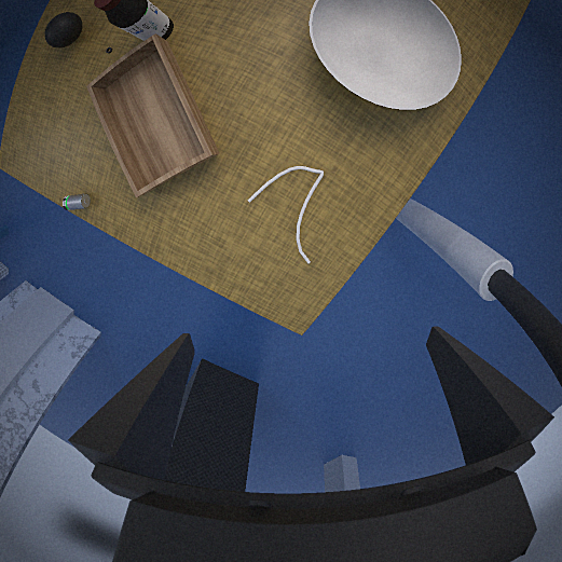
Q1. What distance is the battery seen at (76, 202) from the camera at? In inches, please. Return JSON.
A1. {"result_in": 13.5}

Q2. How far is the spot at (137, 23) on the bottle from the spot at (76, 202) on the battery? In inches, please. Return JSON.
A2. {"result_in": 11.6}

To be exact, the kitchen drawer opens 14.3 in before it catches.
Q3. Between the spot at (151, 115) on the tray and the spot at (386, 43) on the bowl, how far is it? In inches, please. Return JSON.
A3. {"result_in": 13.6}

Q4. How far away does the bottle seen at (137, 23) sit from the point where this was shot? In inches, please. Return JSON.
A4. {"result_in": 7}

